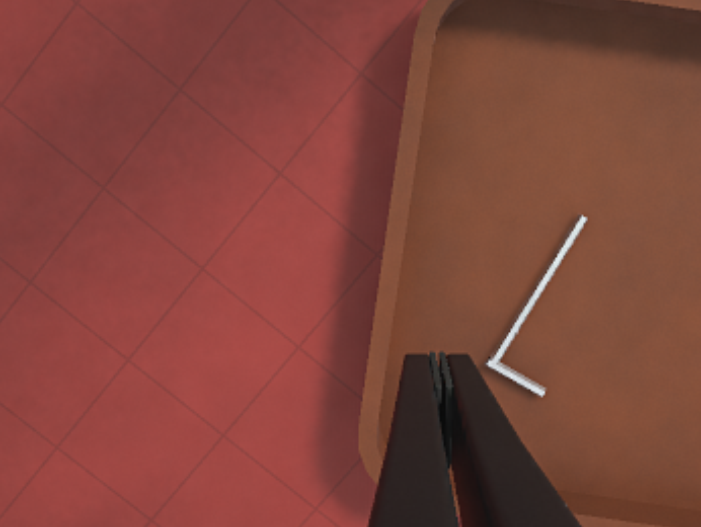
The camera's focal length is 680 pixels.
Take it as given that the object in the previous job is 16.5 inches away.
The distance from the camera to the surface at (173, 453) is 11.7 inches.
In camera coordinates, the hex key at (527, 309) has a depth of 10.5 inches.
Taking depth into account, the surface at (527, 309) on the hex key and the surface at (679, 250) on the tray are 2.6 inches apart.
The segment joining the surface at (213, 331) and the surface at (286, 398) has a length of 1.6 inches.
